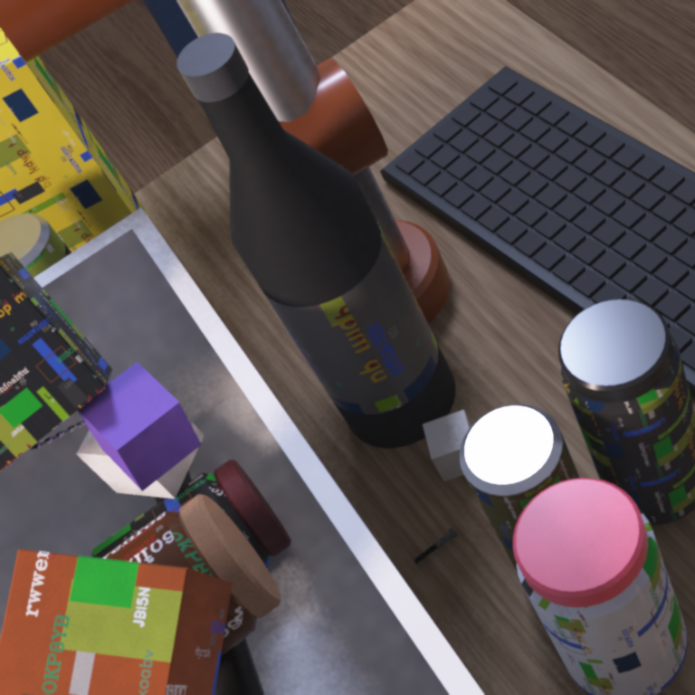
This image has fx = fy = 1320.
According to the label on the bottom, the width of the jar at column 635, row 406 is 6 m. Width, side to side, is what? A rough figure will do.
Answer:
That 6 m doesn't fit this picture. I'd estimate 6 cm.
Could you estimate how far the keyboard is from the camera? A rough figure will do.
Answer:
87 cm.
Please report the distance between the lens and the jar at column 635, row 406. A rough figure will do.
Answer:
66 cm.
